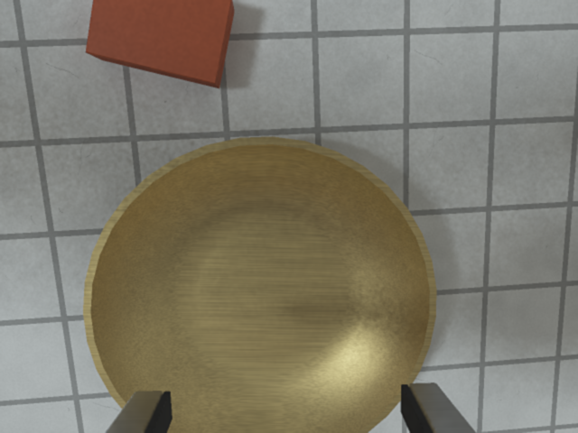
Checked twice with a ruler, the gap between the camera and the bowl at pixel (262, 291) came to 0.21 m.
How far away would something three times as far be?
0.63 m
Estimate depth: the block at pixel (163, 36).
0.171 m
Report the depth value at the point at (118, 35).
0.17 m
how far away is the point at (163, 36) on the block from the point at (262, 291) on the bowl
0.118 m
